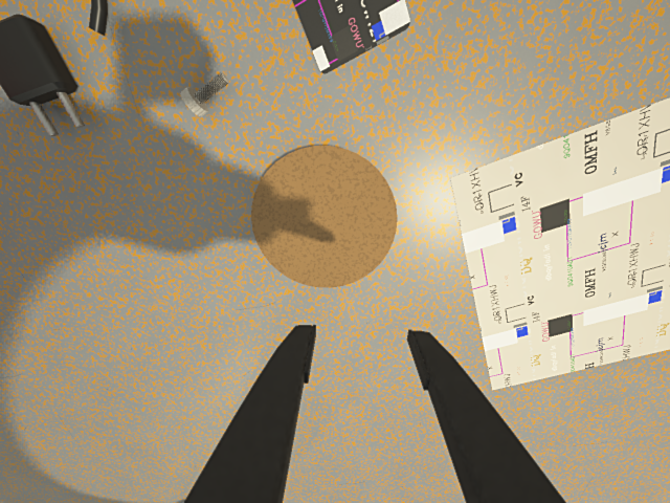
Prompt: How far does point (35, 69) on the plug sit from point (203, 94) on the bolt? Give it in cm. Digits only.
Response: 8.9

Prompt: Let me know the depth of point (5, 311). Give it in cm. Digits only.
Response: 21.2

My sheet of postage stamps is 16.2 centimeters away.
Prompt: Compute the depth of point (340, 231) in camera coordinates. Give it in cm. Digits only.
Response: 17.5

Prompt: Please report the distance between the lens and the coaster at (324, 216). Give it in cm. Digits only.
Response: 17.1

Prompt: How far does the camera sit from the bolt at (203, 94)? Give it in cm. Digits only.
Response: 14

